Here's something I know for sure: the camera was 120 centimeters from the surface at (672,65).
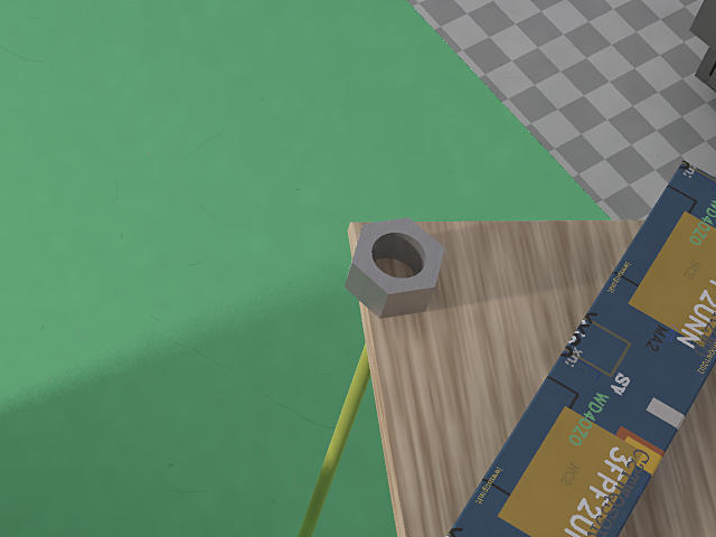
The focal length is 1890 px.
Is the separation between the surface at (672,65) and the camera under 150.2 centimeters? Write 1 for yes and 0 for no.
1
